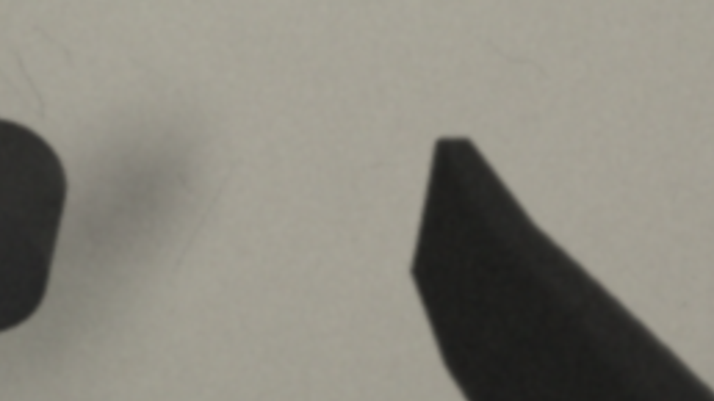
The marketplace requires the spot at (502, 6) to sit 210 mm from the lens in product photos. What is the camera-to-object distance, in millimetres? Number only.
160
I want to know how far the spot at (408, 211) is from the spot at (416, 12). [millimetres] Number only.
45
